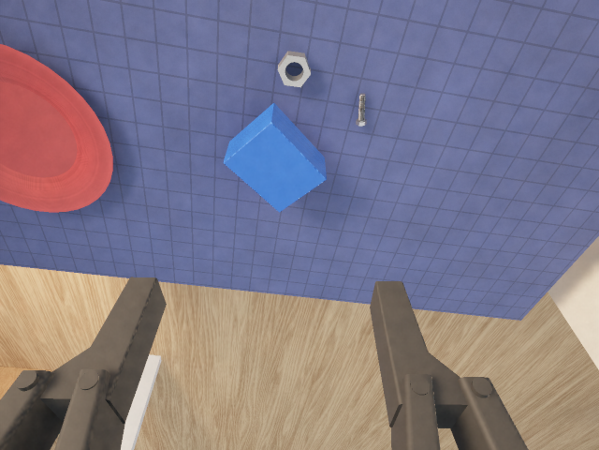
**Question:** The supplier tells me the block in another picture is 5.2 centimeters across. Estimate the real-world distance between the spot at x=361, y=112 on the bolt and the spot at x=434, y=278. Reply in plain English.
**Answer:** Straight-line distance, the spot at x=361, y=112 on the bolt to the spot at x=434, y=278: 27.9 centimeters.

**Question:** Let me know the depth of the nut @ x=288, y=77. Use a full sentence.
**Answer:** The camera is separated from the nut @ x=288, y=77 by 33.3 centimeters.

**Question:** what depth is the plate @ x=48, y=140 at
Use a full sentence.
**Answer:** The distance from the camera to the plate @ x=48, y=140 is 37.8 centimeters.

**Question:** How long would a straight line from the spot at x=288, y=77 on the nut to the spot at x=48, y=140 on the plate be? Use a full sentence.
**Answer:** The segment joining the spot at x=288, y=77 on the nut and the spot at x=48, y=140 on the plate has a length of 25.6 centimeters.

